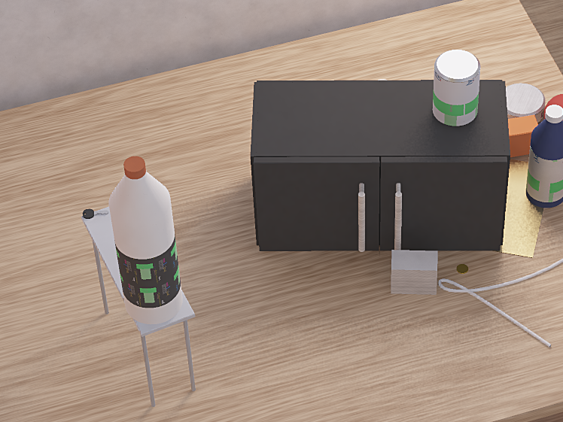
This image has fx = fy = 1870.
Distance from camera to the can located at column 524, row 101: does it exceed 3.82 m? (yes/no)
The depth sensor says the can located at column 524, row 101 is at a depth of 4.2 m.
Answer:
yes
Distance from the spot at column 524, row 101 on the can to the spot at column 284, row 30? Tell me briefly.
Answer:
I get 0.61 m.
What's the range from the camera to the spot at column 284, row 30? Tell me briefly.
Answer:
It's 4.43 m away.
